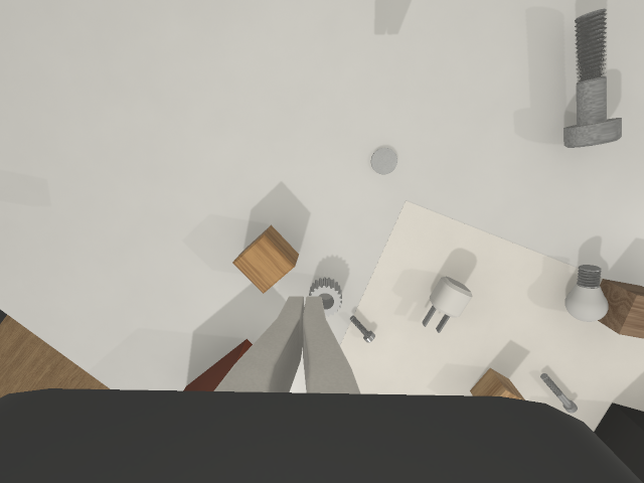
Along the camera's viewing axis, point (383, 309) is 0.28 m out.
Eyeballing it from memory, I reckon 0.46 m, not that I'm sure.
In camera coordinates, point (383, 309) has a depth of 0.28 m.
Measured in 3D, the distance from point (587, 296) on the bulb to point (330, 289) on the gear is 0.19 m.
